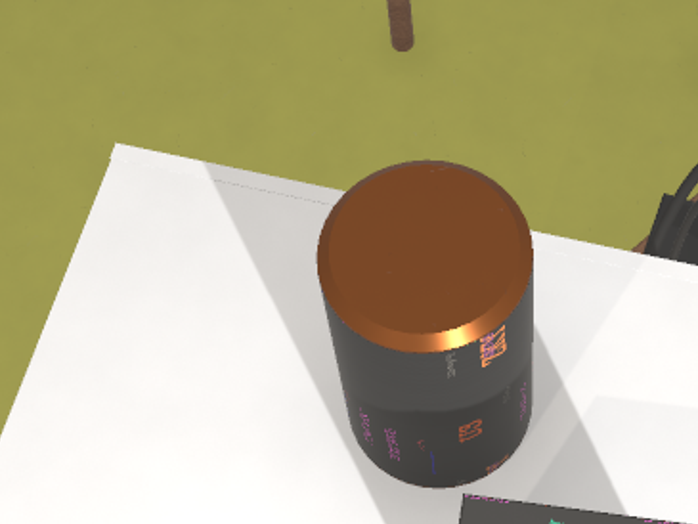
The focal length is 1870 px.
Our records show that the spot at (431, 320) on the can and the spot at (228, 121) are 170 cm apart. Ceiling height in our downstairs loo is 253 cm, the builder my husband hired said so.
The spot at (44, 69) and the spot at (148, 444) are 167 cm apart.
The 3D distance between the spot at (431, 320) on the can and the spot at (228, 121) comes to 170 cm.
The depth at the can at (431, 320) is 55 cm.
